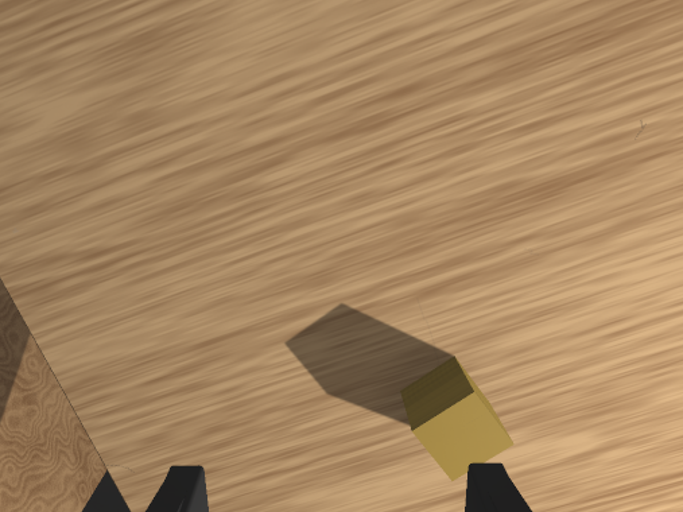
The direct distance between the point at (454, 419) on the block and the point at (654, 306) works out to 10 centimetres.
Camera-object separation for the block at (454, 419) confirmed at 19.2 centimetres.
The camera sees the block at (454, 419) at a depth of 19.2 centimetres.
